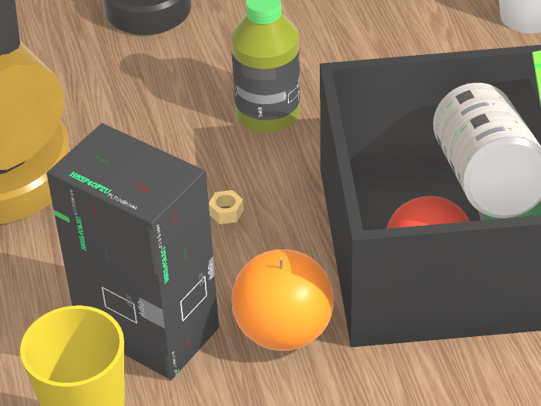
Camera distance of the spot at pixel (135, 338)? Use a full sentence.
The depth of the spot at pixel (135, 338) is 107.5 centimeters.
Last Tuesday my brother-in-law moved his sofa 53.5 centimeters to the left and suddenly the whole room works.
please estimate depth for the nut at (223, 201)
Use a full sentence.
The camera sees the nut at (223, 201) at a depth of 121.1 centimeters.
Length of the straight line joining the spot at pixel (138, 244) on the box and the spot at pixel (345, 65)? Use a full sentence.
The Euclidean distance from the spot at pixel (138, 244) on the box to the spot at pixel (345, 65) measures 26.6 centimeters.
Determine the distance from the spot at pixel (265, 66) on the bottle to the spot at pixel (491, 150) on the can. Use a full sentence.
As the crow flies, the spot at pixel (265, 66) on the bottle to the spot at pixel (491, 150) on the can is 25.7 centimeters.
